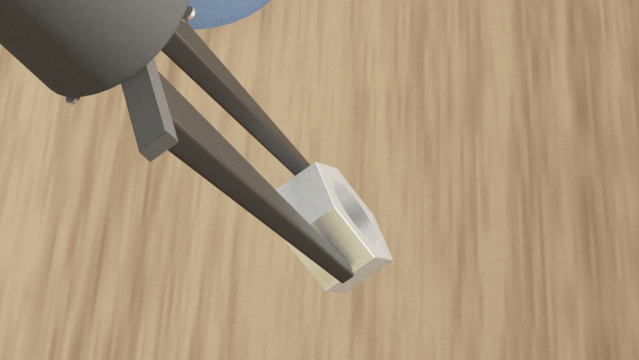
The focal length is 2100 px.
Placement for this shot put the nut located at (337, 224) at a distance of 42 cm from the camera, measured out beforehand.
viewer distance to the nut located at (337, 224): 42 cm.
